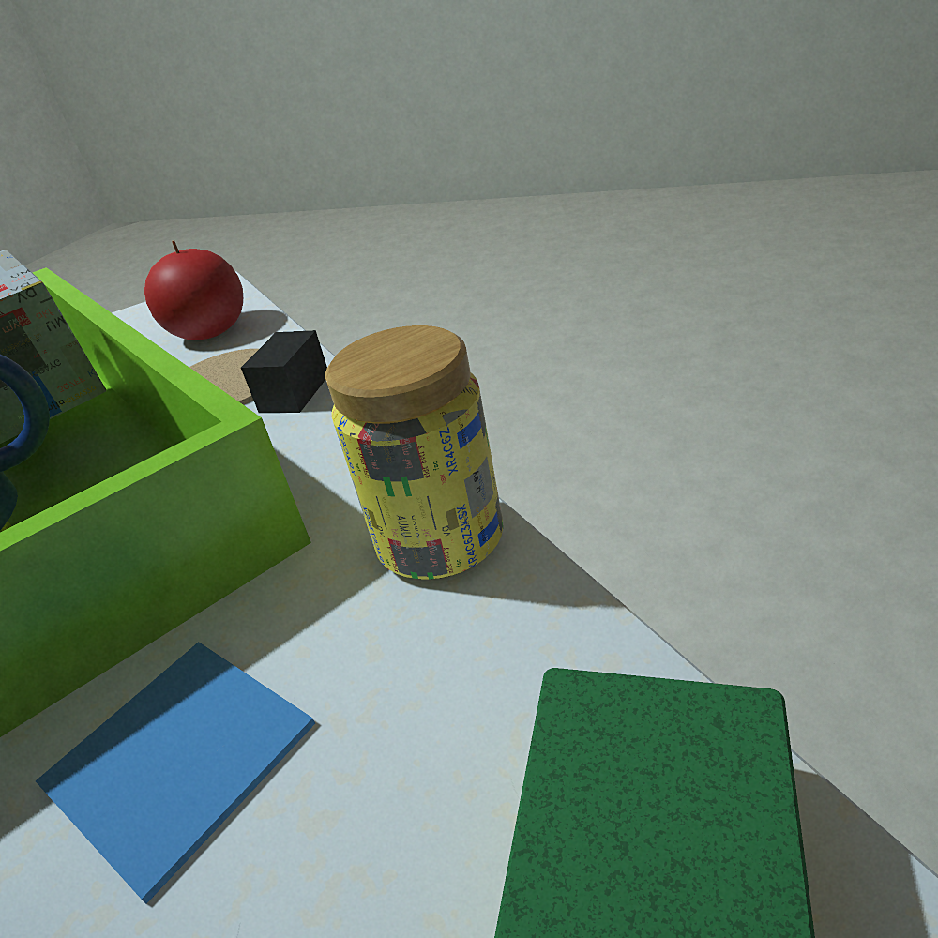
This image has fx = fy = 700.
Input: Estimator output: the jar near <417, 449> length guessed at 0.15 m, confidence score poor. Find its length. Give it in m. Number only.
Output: 0.109
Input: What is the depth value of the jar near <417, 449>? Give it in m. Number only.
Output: 0.268
